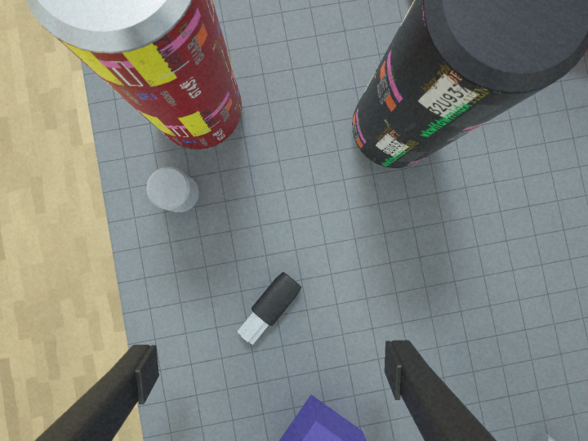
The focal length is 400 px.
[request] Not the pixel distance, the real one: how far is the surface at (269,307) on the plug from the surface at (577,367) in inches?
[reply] 7.6 in
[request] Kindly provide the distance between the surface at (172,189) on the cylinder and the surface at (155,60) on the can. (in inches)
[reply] 3.9 in
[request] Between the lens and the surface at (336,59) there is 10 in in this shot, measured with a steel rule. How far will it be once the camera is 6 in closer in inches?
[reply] 4 in
